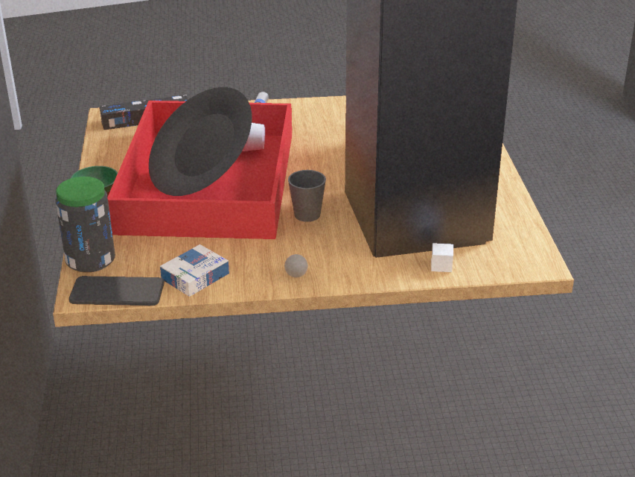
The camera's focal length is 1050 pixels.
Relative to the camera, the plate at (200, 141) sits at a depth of 2.01 metres.
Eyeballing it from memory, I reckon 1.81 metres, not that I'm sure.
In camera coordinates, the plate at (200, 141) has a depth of 2.01 metres.
